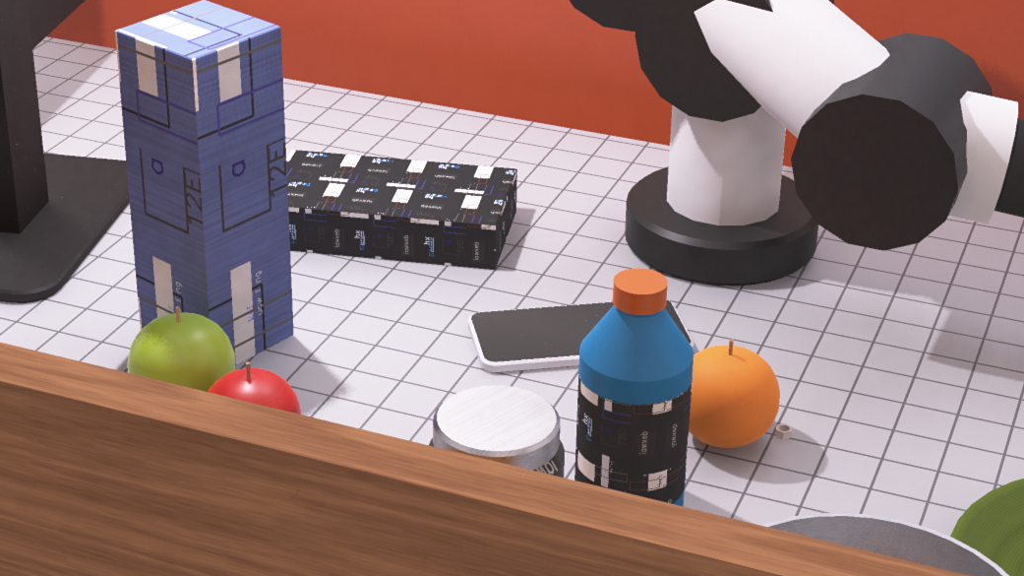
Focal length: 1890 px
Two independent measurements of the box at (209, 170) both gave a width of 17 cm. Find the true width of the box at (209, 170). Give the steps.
Physical size ≈ 17.0 cm (from the question)
There's nothing to calculate: the width is 17.0 cm.
